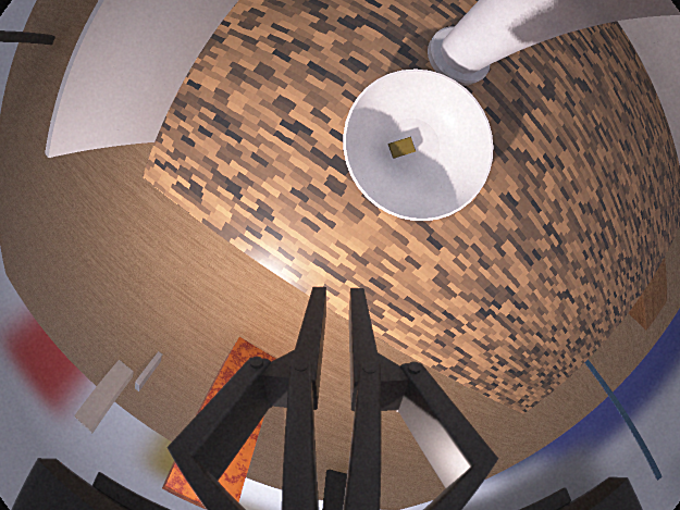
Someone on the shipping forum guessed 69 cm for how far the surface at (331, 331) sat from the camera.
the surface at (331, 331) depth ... 143 cm
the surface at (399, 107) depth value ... 30 cm
